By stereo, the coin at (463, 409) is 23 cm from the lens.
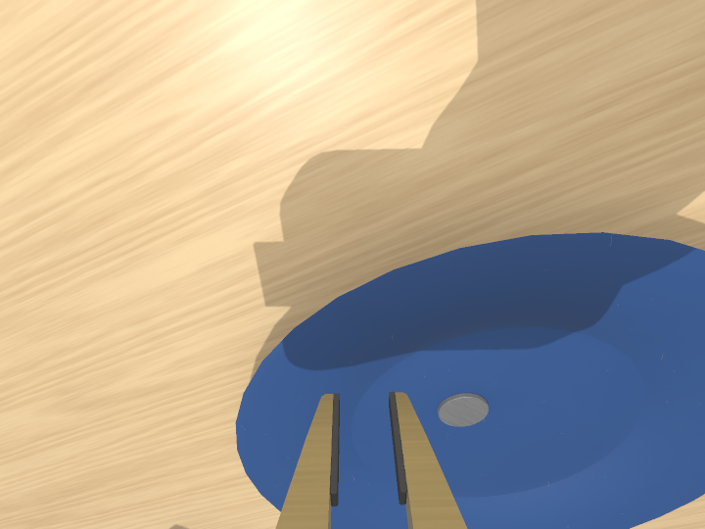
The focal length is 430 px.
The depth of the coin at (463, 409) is 23 cm.
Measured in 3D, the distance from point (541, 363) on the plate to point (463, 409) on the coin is 4.8 cm.
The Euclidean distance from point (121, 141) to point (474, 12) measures 12.3 cm.
